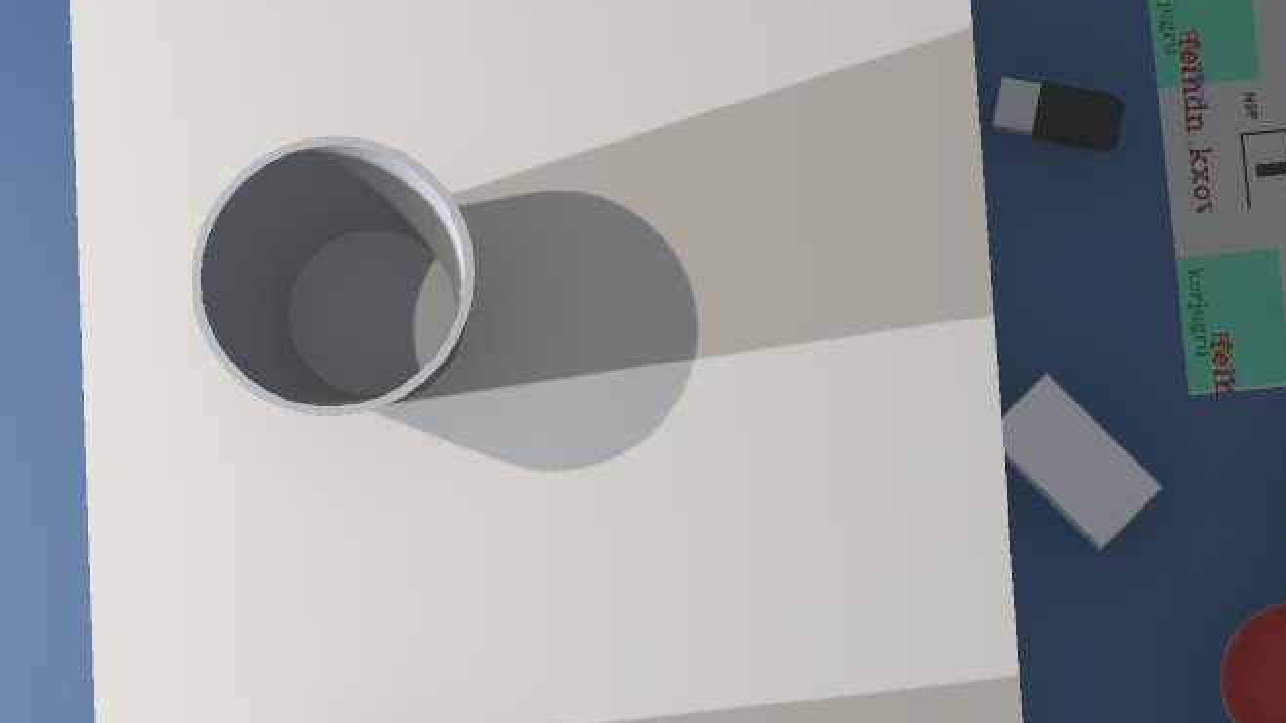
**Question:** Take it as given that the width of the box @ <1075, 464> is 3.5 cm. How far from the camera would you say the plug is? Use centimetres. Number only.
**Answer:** 137.3

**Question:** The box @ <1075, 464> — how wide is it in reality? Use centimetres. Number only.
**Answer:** 3.5

